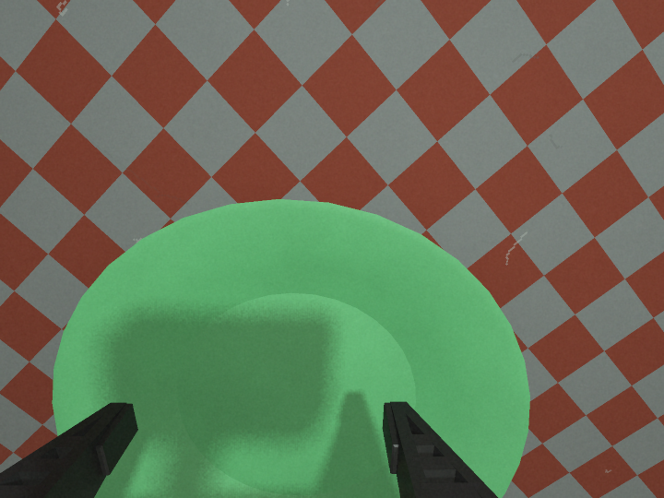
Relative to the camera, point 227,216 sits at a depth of 12 centimeters.
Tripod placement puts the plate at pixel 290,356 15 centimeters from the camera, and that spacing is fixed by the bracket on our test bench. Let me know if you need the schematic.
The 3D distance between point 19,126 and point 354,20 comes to 13 centimeters.
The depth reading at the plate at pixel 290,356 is 15 centimeters.
